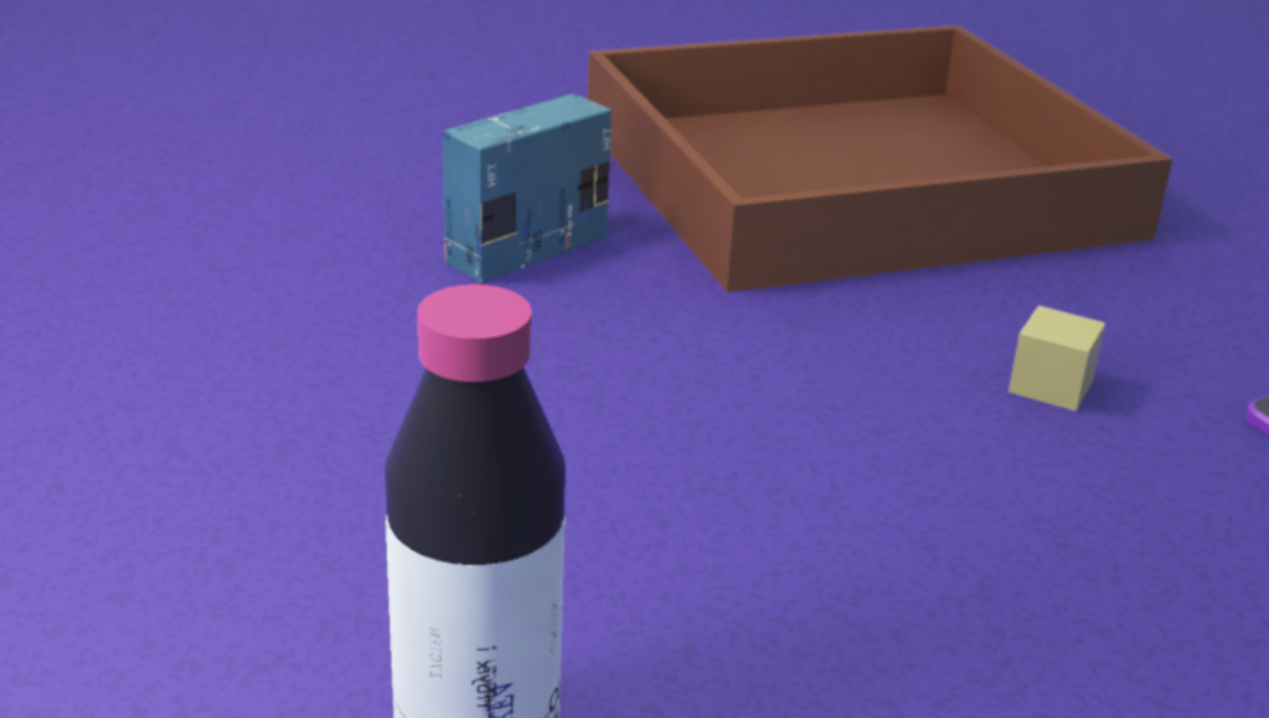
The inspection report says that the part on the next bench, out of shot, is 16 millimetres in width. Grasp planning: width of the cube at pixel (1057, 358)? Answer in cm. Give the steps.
Distance from the camera ≈ 69.8 cm
Edge pixels: (1017, 348), (1094, 368)
Span in the image = √((1094 - 1017)² + (368 - 348)²) = 80 px
Focal length ≈ 1570 px
Actual span = distance from the camera × span in the image / focal length = 69.8 × 80 / 1570 = 3.6 cm
